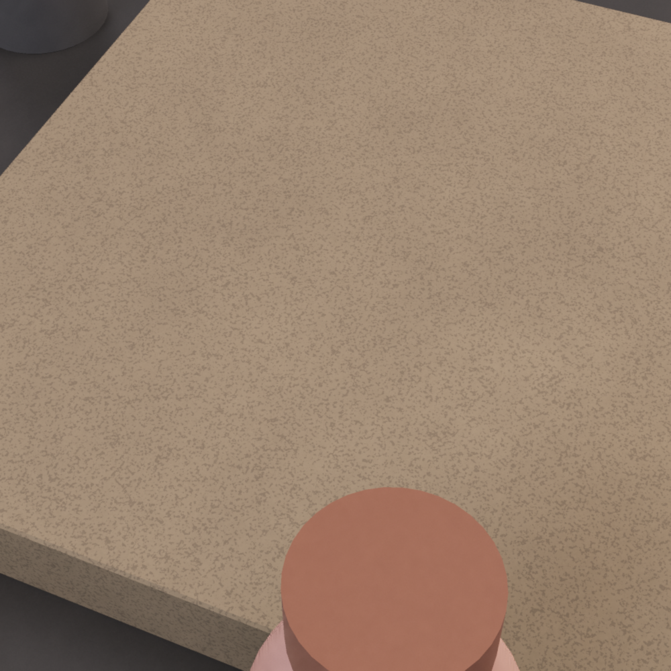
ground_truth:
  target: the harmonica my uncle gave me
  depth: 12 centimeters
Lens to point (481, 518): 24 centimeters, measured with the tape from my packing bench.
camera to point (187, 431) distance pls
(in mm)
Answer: About 253 millimeters
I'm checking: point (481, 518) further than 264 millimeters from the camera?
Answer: No
